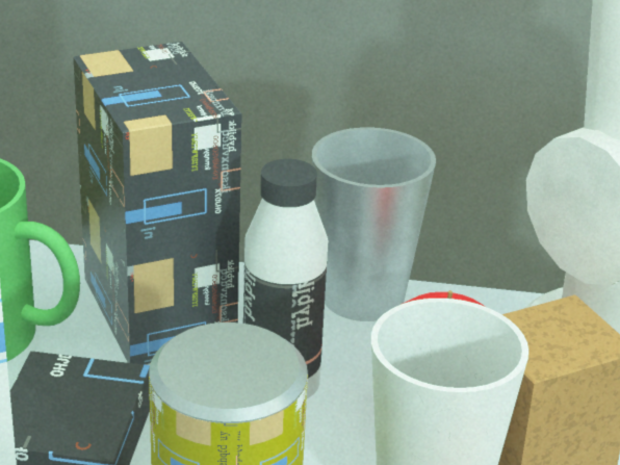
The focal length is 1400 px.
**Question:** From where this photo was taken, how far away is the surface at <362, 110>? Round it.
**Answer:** 108 cm.

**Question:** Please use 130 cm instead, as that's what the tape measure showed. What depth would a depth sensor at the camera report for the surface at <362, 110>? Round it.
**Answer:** 130 cm from the camera.

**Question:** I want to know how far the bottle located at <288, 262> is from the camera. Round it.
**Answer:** That's 91 cm.

